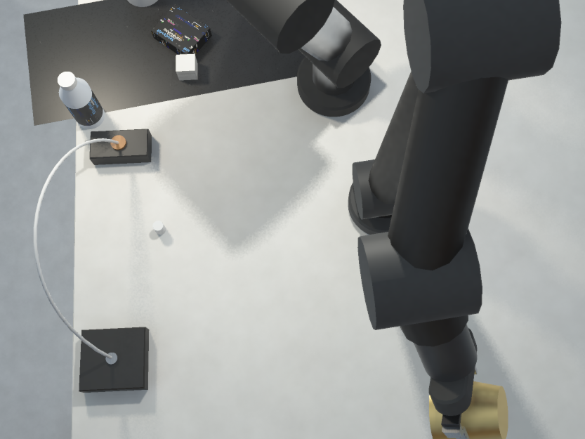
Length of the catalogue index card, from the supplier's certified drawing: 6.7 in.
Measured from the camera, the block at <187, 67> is 54.6 in away.
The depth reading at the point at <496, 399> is 33.8 in.
